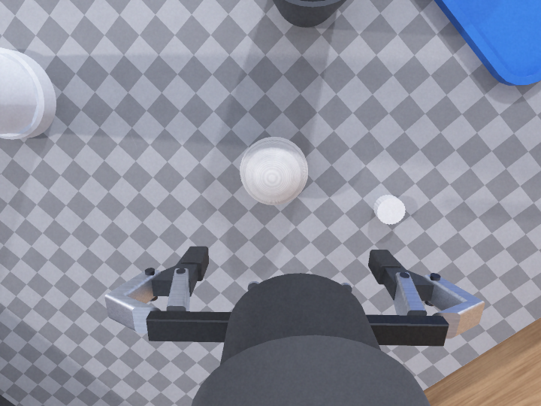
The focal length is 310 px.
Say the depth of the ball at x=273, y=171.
273 millimeters.
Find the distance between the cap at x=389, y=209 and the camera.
329 millimeters.
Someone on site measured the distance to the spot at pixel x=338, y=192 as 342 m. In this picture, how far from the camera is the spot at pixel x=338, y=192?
That 342 m doesn't fit this picture. I'd estimate 342 millimeters.
